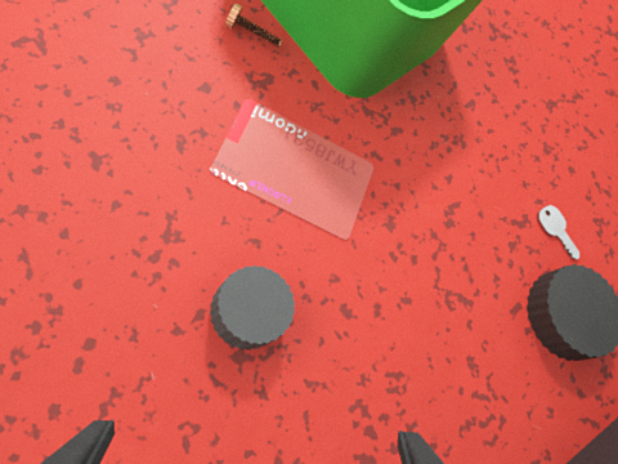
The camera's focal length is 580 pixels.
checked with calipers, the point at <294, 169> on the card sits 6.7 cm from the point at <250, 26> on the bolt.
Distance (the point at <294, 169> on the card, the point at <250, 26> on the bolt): 6.7 cm
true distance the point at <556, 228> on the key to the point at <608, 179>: 5.2 cm
